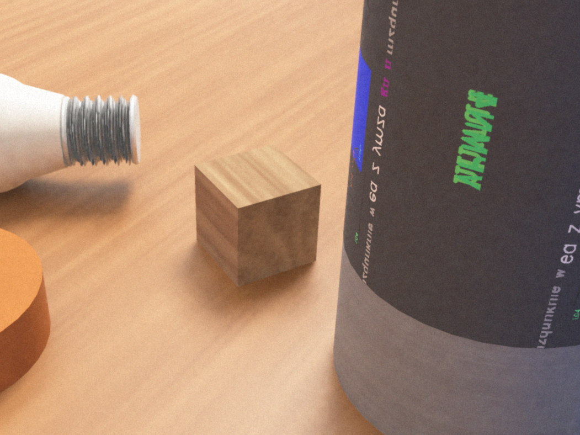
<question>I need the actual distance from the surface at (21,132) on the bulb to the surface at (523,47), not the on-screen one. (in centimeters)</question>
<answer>Around 18.6 centimeters.</answer>
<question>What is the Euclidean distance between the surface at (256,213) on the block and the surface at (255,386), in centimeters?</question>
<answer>Around 5.3 centimeters.</answer>
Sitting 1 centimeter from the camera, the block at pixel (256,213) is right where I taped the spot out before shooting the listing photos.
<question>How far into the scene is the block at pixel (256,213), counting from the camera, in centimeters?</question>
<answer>It looks closer to 24.7 centimeters, so I'd double-check that 1 centimeter.</answer>
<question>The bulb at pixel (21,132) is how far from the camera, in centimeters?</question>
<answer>Around 27.6 centimeters.</answer>
